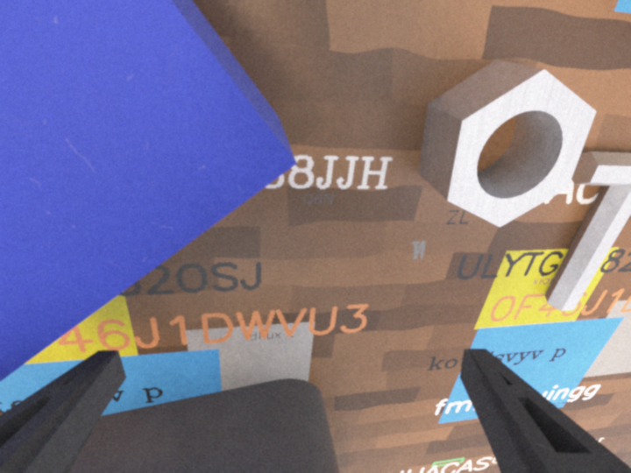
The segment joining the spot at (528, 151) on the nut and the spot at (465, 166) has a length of 2.5 cm.
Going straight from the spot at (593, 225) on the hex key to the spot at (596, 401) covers 12.7 cm.
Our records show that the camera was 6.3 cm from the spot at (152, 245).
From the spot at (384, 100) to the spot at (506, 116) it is 2.7 cm.
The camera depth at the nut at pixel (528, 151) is 9.5 cm.
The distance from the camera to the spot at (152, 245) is 6.3 cm.
